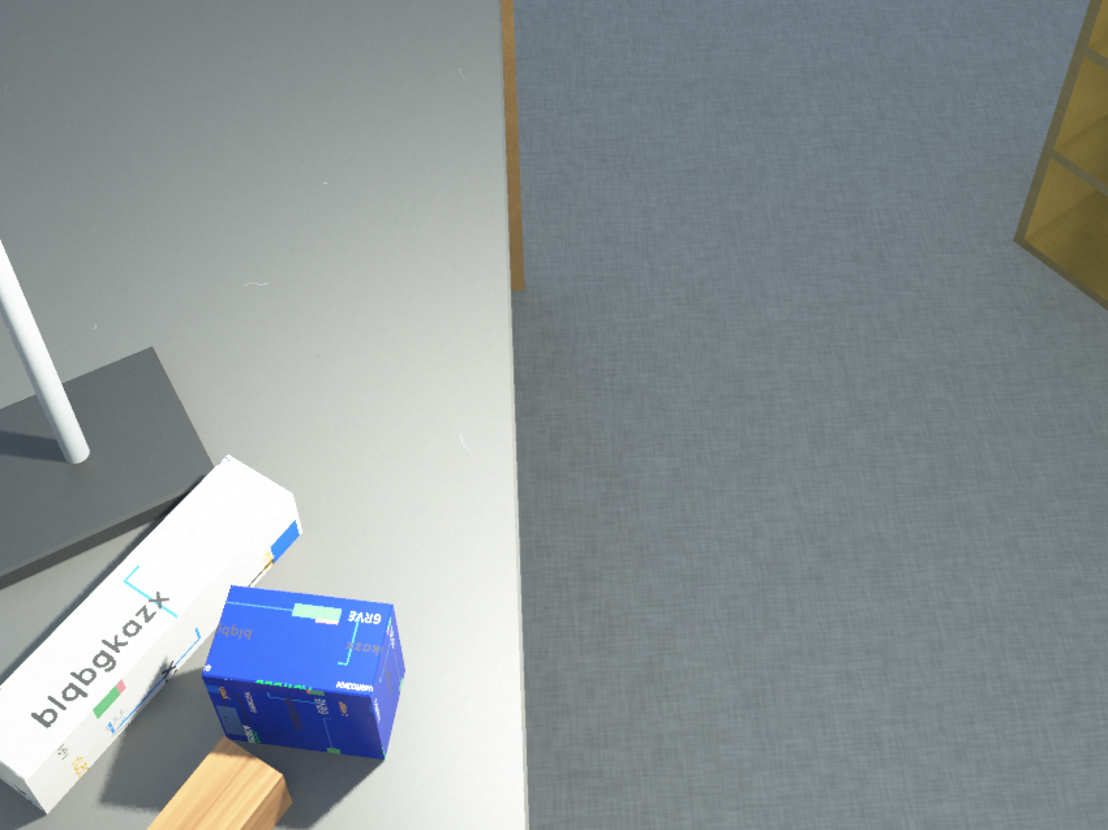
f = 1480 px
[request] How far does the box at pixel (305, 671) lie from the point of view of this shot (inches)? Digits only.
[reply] 26.9
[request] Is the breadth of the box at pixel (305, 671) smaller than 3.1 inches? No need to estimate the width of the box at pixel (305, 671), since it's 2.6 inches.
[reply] yep
